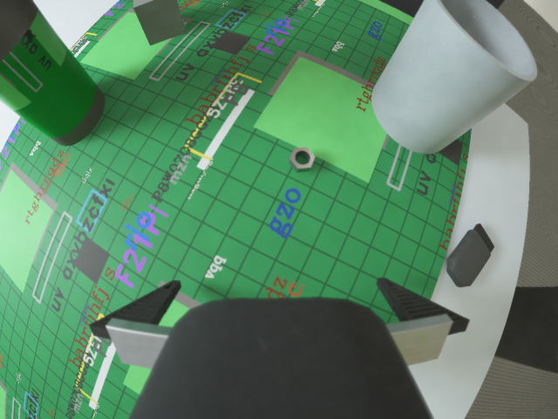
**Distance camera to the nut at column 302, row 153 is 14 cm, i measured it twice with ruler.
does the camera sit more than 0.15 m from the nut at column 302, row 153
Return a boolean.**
False

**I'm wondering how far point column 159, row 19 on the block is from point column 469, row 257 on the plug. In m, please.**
0.25

